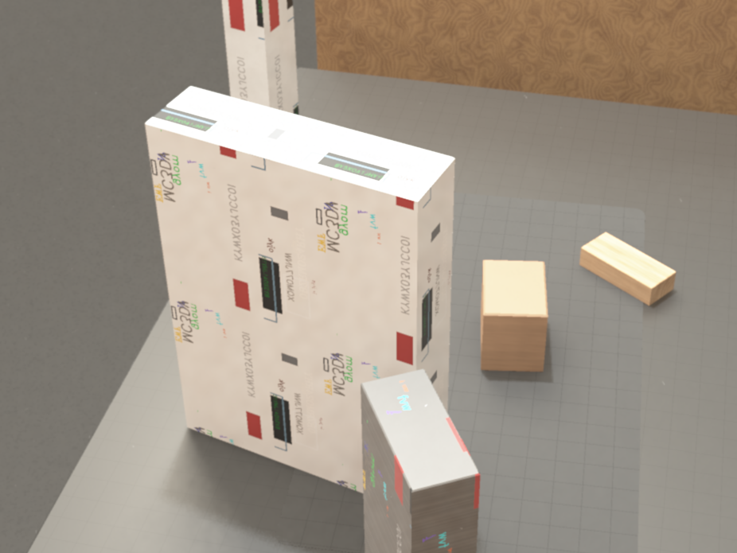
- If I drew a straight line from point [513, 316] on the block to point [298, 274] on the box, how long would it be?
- About 0.224 m.
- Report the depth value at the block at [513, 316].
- 1.013 m from the camera.
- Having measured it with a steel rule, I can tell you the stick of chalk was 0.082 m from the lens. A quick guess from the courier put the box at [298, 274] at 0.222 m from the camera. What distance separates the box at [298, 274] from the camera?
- The camera is 0.854 m from the box at [298, 274].
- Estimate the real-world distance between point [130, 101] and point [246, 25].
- 1.465 m or so.
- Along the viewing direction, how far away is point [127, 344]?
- The camera is 2.011 m from point [127, 344].
